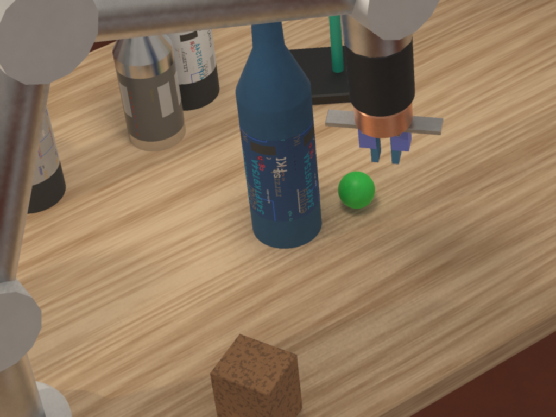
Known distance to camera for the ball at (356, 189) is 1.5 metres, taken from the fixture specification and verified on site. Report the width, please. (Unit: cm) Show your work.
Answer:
Distance from the camera = 150.0 cm (given)
Endpoints: (337, 189), (374, 189)
Size in pixels = 374 - 337 = 37 px
Focal length: about 1420 px
Physical size = distance from the camera * size in pixels / focal length = 150.0 * 37 / 1420 = 3.9 cm
